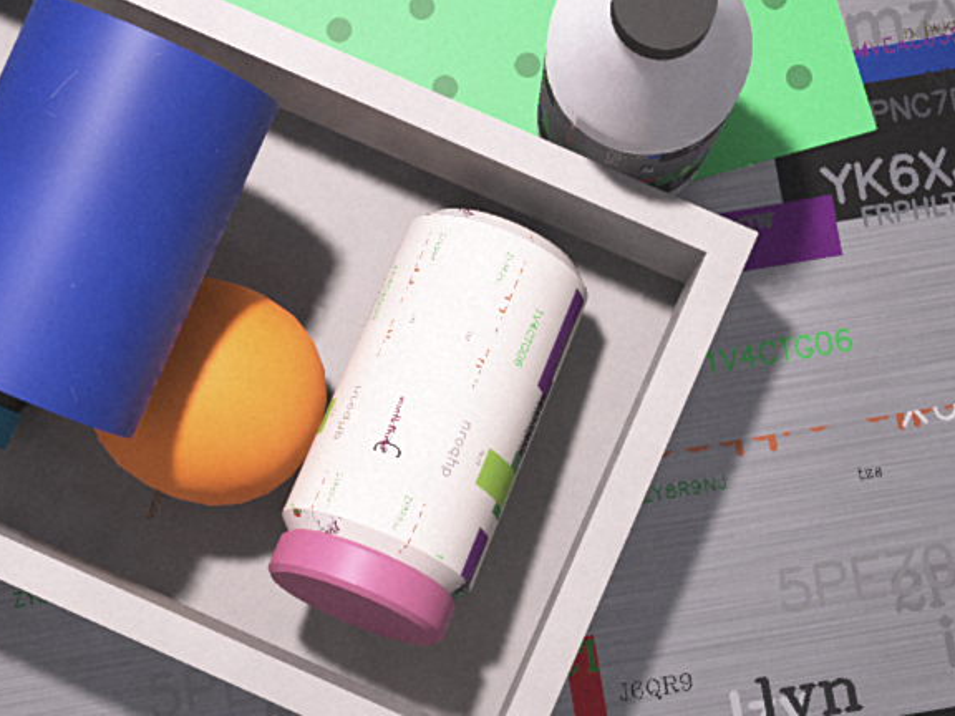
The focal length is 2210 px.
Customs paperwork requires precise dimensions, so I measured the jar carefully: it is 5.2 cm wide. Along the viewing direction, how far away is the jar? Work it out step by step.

Actual span ≈ 5.2 cm (as stated)
Edge pixels: (339, 386), (523, 460)
Apparent span = √((523 - 339)² + (460 - 386)²) = 198 px
Depth = focal length × actual span / apparent span = 2210 × 5.2 / 198 = 58.0 cm
